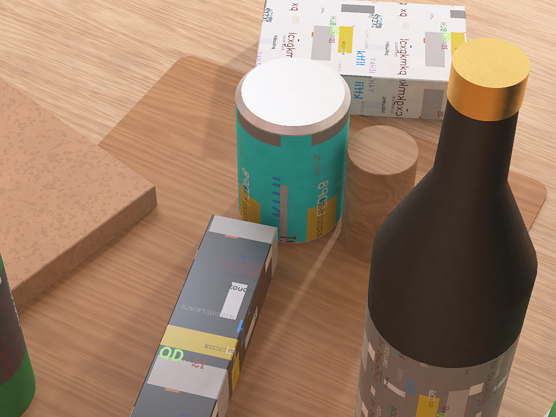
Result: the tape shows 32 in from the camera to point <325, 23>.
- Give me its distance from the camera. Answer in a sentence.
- The camera sees point <325, 23> at a depth of 32 in.
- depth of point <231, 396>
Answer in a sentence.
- The range from the camera to point <231, 396> is 25 in.
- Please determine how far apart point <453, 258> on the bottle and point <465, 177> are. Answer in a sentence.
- Between point <453, 258> on the bottle and point <465, 177>, the distance is 1.5 in.
